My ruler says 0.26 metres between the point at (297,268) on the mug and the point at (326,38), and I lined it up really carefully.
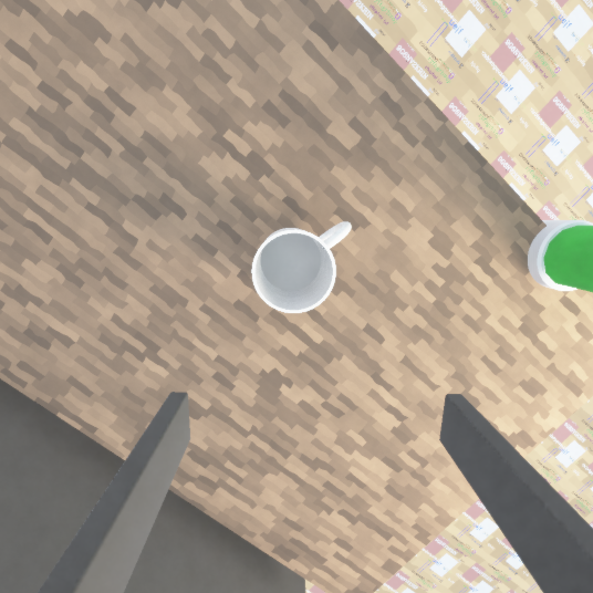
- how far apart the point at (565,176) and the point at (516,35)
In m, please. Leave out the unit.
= 0.546
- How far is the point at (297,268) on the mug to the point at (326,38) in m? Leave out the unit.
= 0.26
